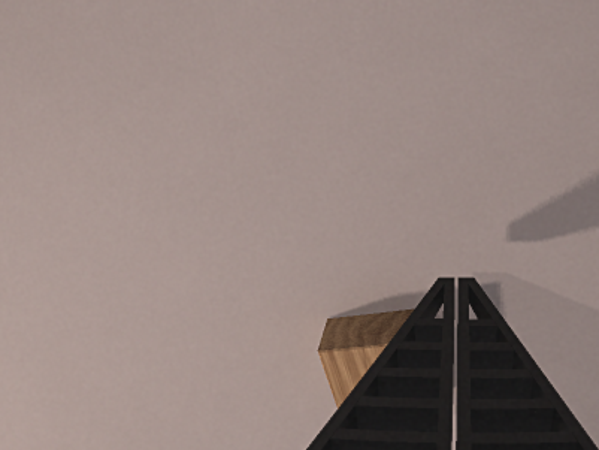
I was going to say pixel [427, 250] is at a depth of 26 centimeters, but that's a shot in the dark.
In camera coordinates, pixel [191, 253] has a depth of 17.9 centimeters.
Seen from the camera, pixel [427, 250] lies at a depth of 16.2 centimeters.
